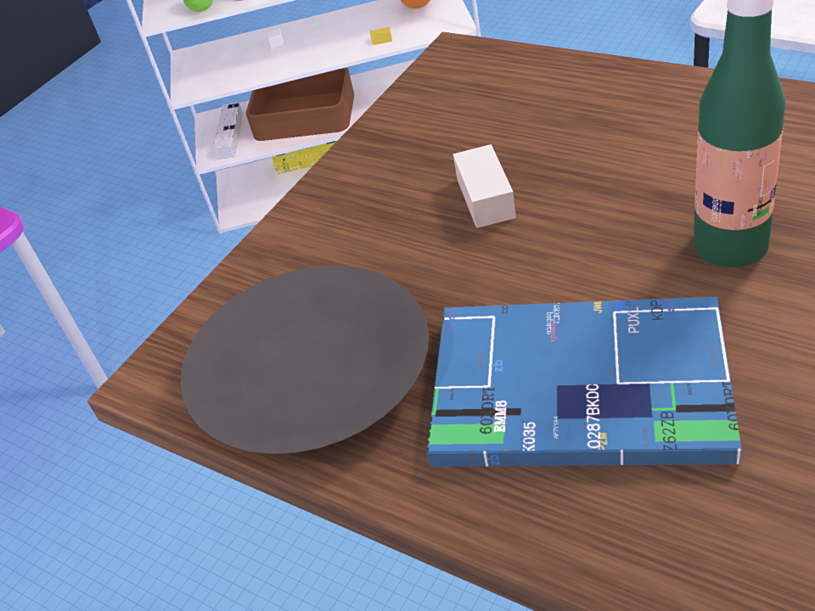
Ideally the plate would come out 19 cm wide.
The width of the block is 4 cm.
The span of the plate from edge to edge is 20 cm.
